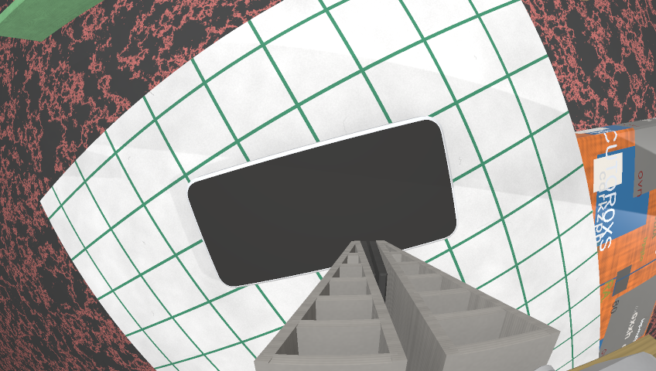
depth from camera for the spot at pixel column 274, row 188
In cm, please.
approx. 17.3 cm

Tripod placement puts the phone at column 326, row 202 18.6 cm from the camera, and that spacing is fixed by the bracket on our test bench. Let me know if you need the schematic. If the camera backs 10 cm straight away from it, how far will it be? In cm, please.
28.6 cm

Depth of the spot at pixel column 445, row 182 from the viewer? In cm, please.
approx. 18.2 cm

